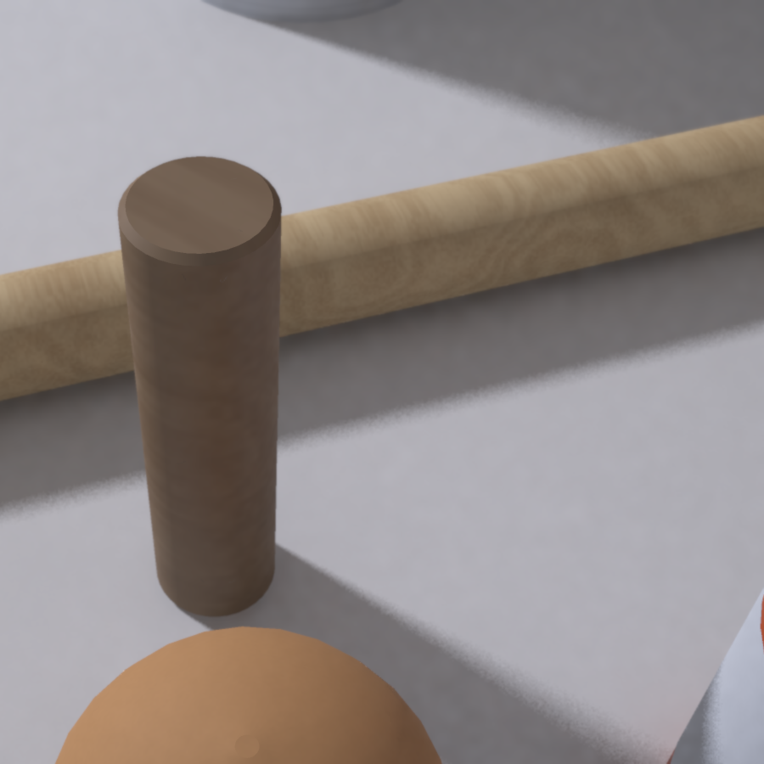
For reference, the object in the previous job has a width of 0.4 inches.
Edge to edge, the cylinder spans 0.8 inches.
